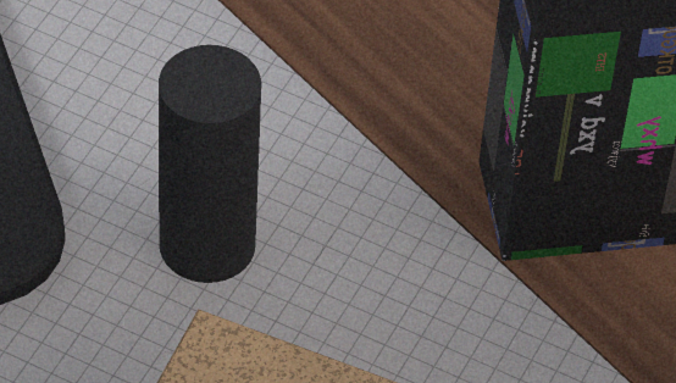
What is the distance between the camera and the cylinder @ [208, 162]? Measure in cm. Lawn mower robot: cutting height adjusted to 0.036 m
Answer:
84.1
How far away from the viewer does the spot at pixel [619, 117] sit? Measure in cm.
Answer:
84.7
